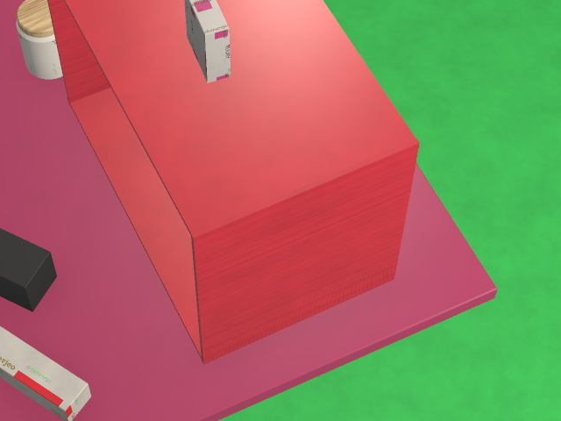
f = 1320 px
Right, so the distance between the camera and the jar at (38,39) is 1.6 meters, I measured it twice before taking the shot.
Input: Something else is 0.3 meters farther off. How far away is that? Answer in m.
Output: That would be 1.9 meters.
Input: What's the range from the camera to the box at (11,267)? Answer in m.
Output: 1.46 meters.
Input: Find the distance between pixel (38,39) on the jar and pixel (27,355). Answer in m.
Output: It comes to 0.4 meters.
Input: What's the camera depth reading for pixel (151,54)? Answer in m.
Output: It's 1.34 meters away.
